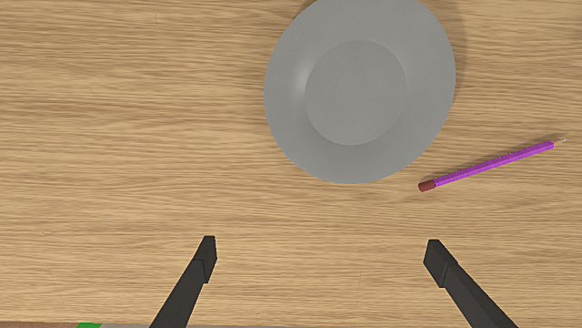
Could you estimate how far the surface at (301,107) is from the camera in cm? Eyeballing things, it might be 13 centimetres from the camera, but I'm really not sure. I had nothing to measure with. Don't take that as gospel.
22.4 centimetres
